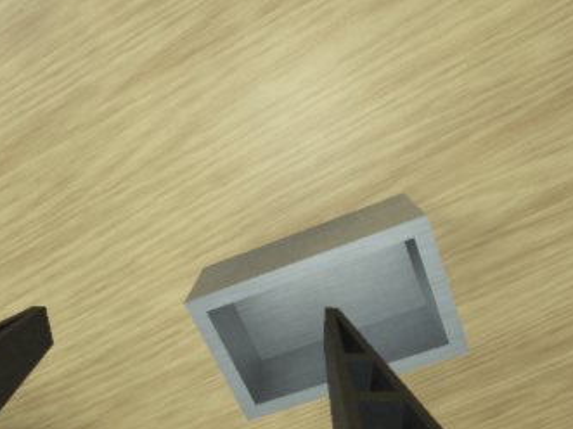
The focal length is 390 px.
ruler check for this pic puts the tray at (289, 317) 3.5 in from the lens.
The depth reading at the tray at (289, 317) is 3.5 in.
